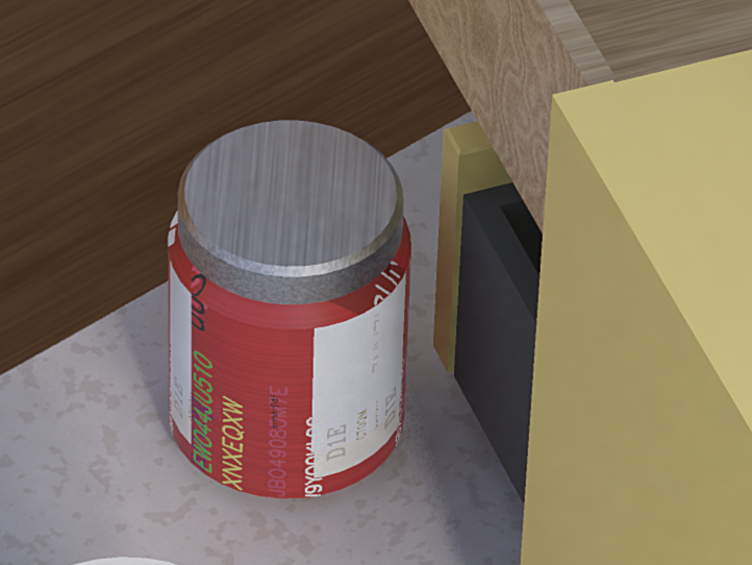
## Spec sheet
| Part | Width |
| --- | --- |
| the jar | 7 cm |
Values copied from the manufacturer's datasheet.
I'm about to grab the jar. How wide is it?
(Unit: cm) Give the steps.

Physical size = 7.0 cm (as stated)
There's nothing to calculate: the width is 7.0 cm.
